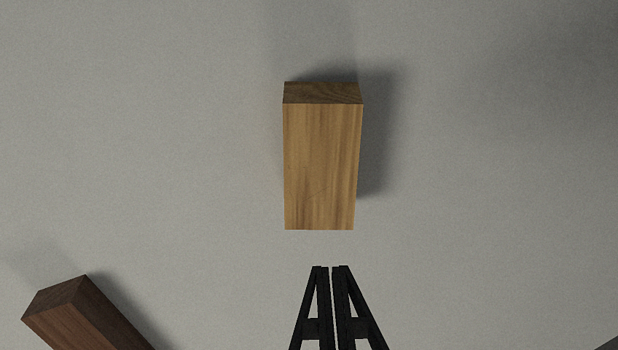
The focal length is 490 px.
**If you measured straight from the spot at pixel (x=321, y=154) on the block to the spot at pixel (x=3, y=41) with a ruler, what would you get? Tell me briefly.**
Just about 13.2 centimeters.

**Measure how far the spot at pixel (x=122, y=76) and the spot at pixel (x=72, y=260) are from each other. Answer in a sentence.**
They're about 11 centimeters apart.

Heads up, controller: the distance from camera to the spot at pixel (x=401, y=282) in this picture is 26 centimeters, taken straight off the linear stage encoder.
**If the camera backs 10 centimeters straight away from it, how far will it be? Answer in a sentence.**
That would be 36 centimeters.

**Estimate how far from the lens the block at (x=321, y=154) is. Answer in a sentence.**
The camera is 19.2 centimeters from the block at (x=321, y=154).

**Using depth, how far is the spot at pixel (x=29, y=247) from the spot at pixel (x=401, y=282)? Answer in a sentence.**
I get 19.2 centimeters.

